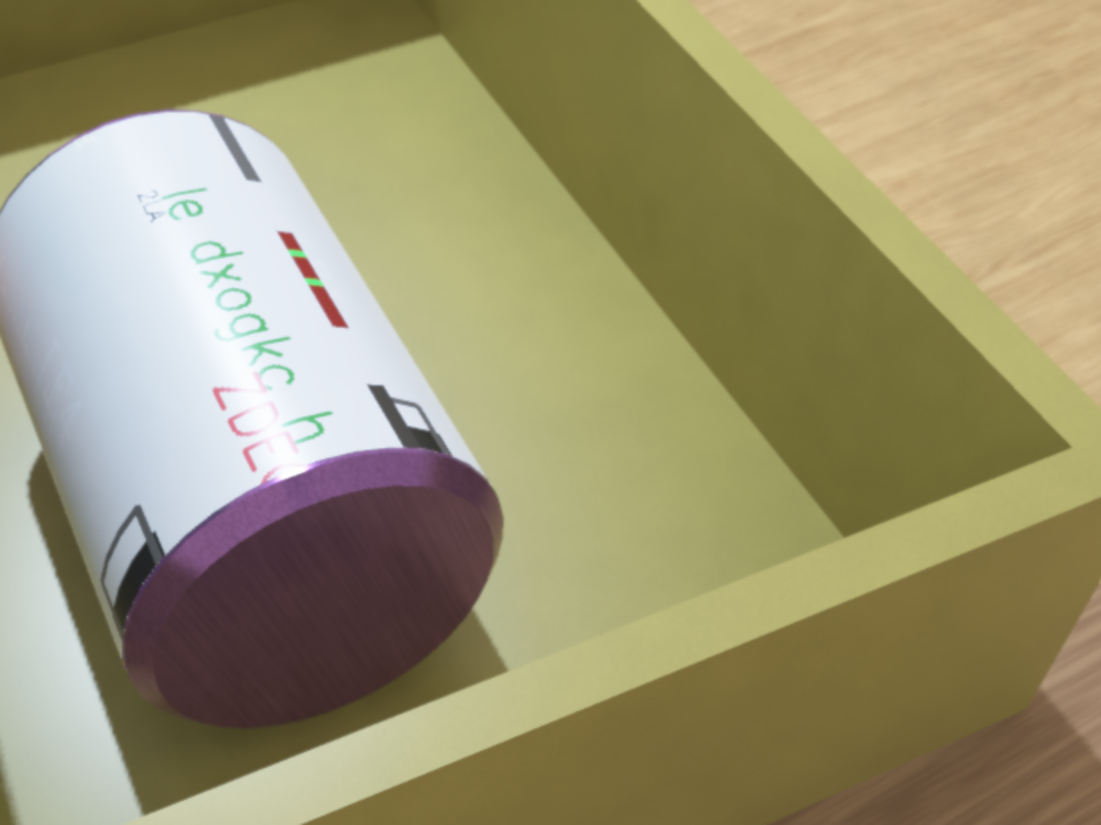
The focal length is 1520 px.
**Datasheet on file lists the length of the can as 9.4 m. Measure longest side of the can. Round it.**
About 0.13 m, going by the photo. Is 9.4 m a typo?

